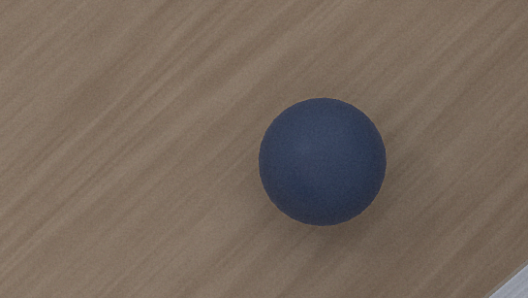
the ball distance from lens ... 47 cm
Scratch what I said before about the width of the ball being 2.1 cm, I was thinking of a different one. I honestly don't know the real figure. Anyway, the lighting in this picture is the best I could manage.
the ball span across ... 4.2 cm
